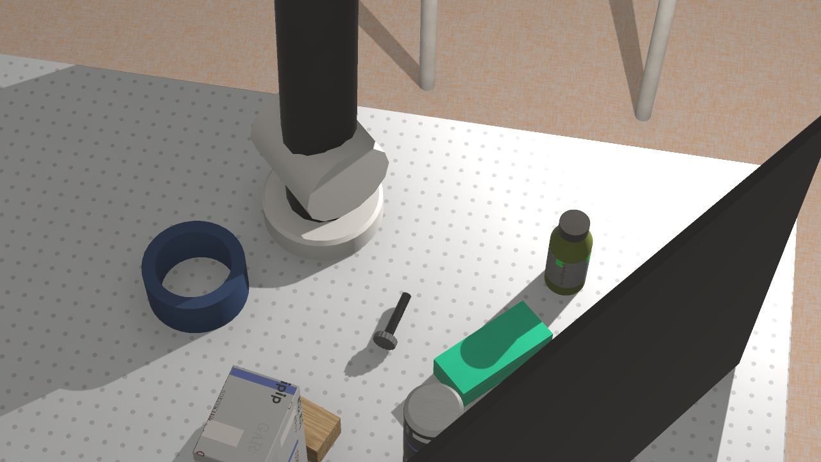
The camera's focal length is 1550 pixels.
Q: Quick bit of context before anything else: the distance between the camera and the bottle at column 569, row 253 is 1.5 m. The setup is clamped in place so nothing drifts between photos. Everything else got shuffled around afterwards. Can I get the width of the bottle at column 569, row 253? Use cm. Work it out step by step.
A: Depth = 150.0 cm (from the question)
Edges: (548, 248), (589, 256)
Span in pixels = √((589 - 548)² + (256 - 248)²) = 42 px
Actual span = depth · span in pixels / focal length = 150.0 · 42 / 1550 = 4.1 cm
